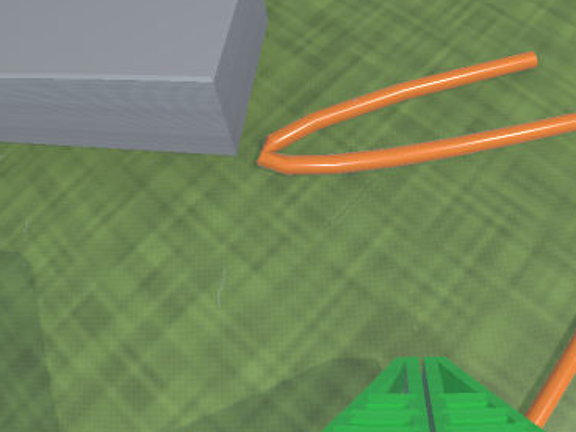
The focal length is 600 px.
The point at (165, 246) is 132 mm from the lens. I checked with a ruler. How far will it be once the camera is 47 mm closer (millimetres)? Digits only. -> 85
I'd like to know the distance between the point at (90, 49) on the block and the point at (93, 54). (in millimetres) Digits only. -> 2
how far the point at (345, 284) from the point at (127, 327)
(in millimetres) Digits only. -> 47
